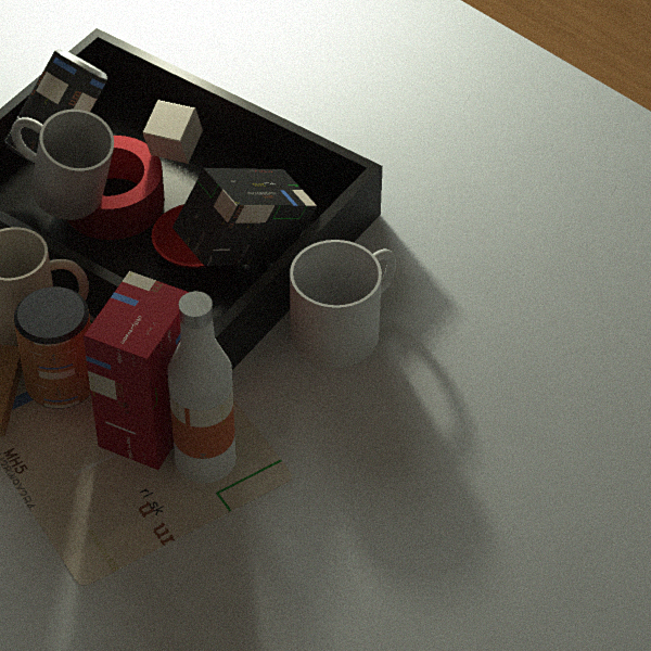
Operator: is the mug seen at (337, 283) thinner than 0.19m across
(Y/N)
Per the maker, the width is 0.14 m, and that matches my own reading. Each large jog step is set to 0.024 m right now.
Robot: Y
